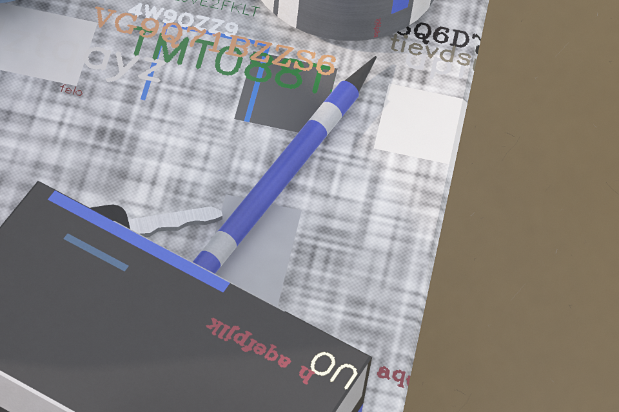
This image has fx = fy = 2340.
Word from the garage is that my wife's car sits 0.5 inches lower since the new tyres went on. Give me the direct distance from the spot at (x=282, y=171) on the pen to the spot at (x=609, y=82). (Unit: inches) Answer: 34.3 inches
